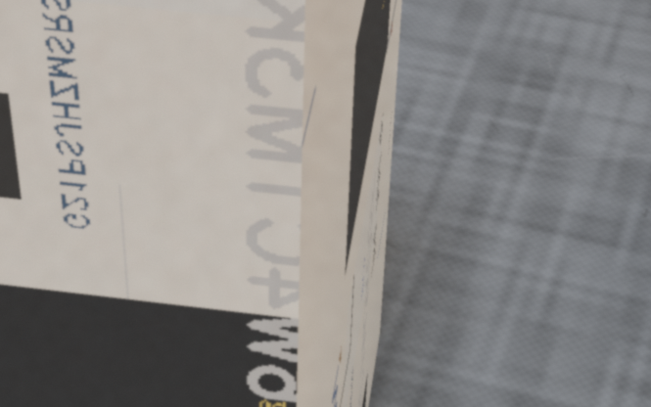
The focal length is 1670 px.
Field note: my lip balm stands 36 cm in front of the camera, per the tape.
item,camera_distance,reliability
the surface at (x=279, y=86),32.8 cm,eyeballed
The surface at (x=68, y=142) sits 19.7 cm from the camera.
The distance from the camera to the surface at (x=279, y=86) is 18.7 cm.
